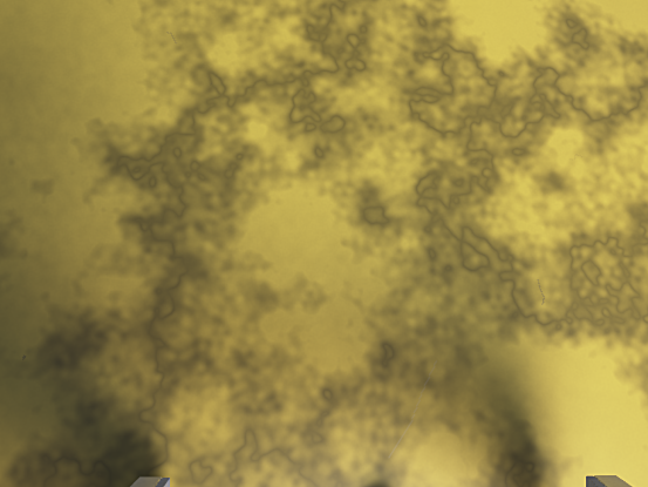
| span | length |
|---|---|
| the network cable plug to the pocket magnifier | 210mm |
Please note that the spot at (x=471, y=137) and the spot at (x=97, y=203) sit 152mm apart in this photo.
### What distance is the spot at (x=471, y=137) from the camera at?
275mm.

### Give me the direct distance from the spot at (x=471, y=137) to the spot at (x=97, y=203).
152mm.

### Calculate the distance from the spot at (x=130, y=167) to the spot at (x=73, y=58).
52mm.

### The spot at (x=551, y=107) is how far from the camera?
283mm.

